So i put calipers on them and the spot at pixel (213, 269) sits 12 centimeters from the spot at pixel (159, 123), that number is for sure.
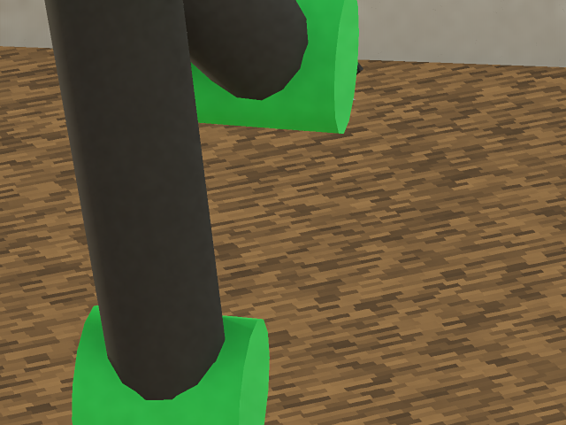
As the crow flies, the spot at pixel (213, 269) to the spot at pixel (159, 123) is 12 centimeters.
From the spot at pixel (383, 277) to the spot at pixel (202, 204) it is 249 centimeters.
